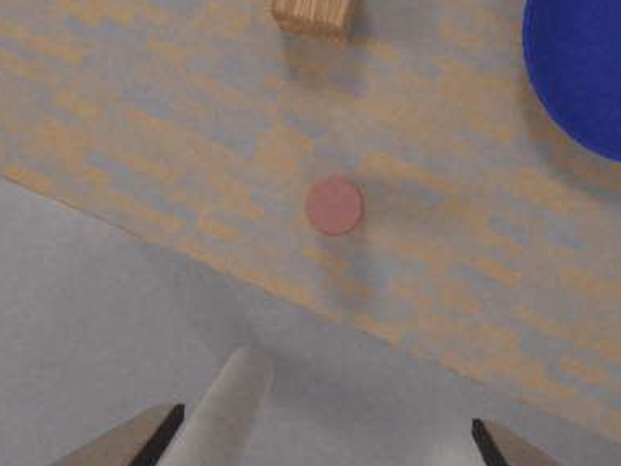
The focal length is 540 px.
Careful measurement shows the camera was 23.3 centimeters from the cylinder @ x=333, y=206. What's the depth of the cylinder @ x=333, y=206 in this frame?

Measured from the camera, the cylinder @ x=333, y=206 is 23.3 centimeters away.

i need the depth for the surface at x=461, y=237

The depth of the surface at x=461, y=237 is 28.5 centimeters.

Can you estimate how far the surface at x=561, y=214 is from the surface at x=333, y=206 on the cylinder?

A straight line from the surface at x=333, y=206 on the cylinder to the surface at x=561, y=214 would be 13.3 centimeters long.

